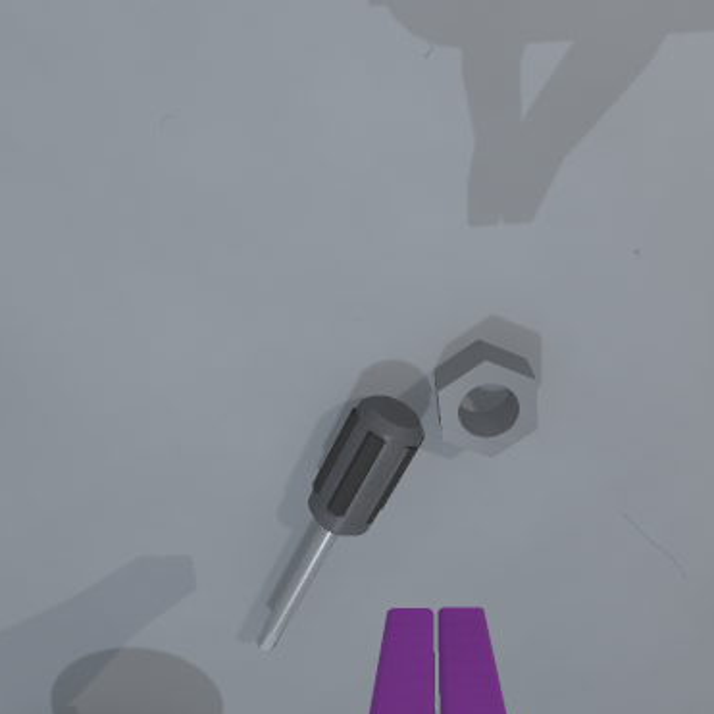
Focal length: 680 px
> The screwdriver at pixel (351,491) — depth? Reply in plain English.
Seen from the camera, the screwdriver at pixel (351,491) lies at a depth of 22.1 centimetres.
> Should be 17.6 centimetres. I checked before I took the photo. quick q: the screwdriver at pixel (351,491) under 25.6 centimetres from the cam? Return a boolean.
True
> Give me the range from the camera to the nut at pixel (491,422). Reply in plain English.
The distance between the lens and the nut at pixel (491,422) is 18.3 centimetres.
